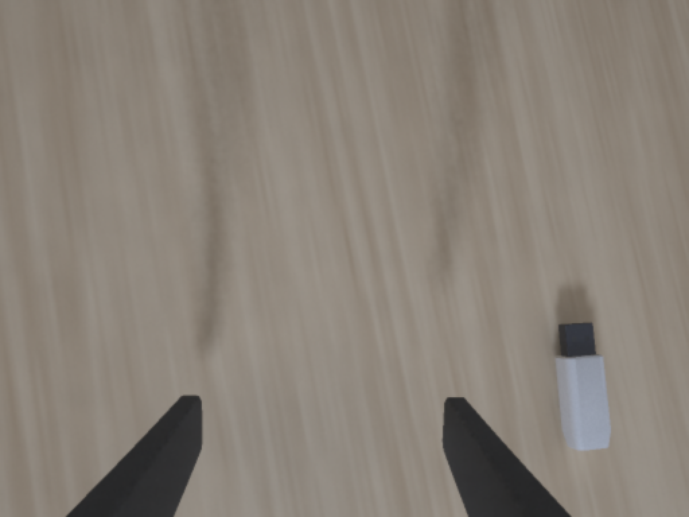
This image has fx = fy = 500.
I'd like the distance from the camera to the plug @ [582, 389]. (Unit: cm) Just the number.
18.3
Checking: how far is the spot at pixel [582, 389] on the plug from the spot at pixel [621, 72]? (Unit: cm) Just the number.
13.6
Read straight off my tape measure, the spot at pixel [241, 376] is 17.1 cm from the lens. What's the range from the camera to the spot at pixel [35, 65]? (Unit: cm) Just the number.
17
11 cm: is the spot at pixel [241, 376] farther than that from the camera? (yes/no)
Yes
